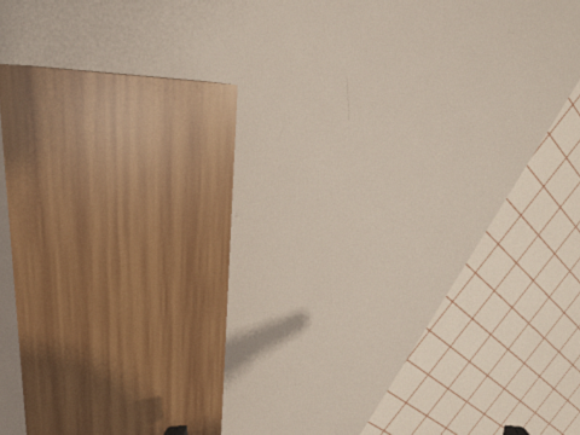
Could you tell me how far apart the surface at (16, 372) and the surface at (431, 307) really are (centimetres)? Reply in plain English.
Measured point to point, the surface at (16, 372) and the surface at (431, 307) are 14.9 cm apart.

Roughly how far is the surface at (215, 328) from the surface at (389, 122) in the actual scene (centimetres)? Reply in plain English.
The Euclidean distance from the surface at (215, 328) to the surface at (389, 122) measures 9.2 cm.

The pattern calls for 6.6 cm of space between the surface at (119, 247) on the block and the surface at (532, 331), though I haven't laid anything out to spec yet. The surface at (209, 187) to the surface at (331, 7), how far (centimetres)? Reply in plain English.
The direct distance between the surface at (209, 187) and the surface at (331, 7) works out to 7.6 cm.

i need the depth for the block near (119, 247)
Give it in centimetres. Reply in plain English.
Seen from the camera, the block near (119, 247) lies at a depth of 10.6 cm.

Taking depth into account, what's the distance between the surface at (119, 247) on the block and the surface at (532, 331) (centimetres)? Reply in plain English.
Taking depth into account, the surface at (119, 247) on the block and the surface at (532, 331) are 19.6 cm apart.

